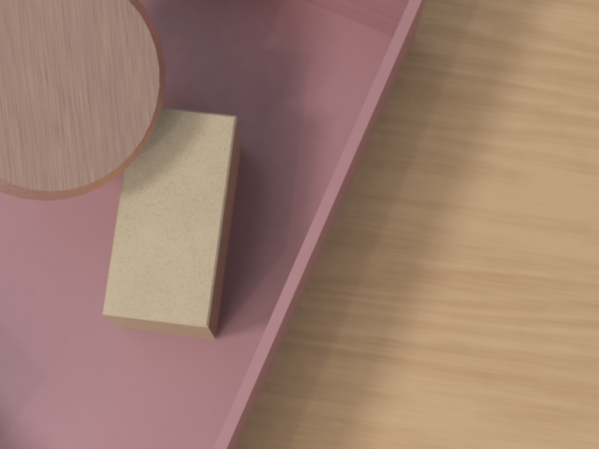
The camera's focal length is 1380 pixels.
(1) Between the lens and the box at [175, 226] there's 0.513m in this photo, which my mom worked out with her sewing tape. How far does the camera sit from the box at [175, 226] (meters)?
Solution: 0.513m
